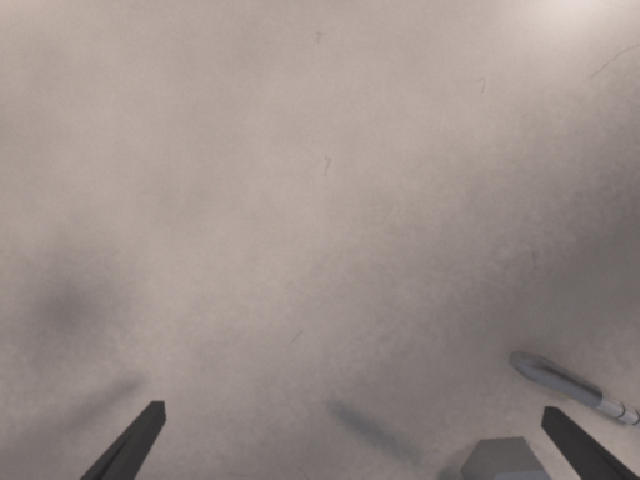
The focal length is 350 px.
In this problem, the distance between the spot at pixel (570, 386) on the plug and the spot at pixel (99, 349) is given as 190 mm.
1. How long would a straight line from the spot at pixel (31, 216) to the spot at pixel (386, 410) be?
162 mm
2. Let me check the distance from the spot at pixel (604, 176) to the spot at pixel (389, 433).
132 mm
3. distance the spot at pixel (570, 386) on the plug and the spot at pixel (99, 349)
190 mm
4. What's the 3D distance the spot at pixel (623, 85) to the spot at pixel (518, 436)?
142 mm
